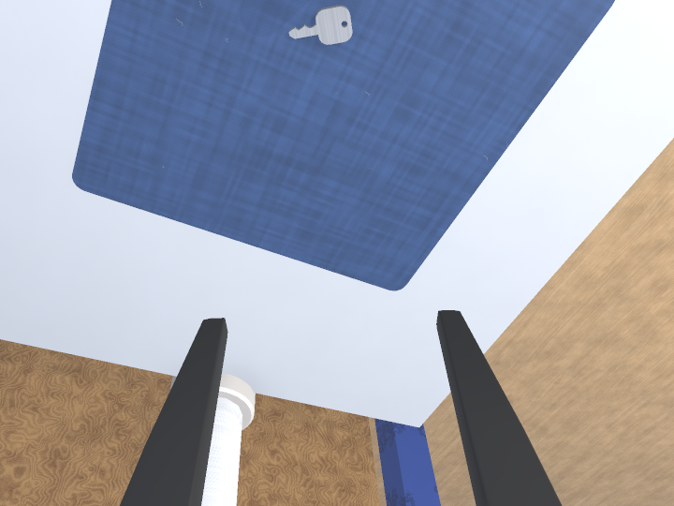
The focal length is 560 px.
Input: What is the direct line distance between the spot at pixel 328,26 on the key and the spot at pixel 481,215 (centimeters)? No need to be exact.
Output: 20 centimeters
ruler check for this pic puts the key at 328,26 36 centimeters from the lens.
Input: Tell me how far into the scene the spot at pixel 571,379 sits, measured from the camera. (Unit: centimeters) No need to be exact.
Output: 167 centimeters
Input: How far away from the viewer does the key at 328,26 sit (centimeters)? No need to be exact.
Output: 36 centimeters
